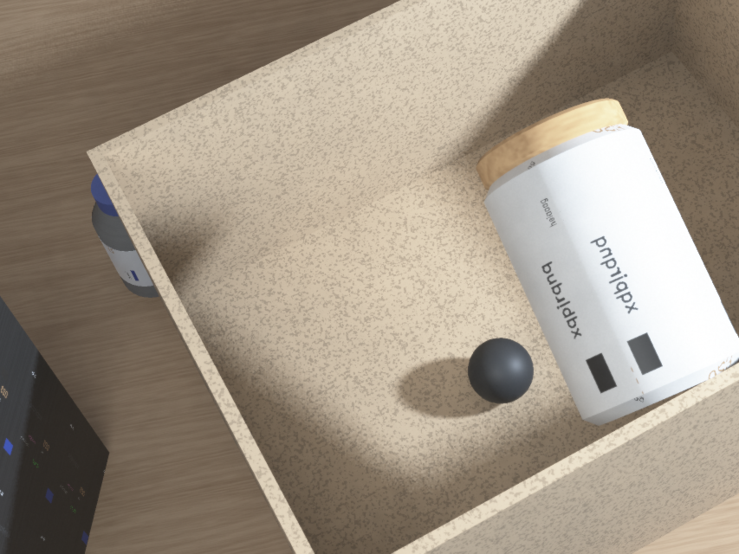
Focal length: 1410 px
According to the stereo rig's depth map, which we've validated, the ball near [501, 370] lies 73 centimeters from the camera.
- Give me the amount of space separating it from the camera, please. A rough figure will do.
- 73 centimeters
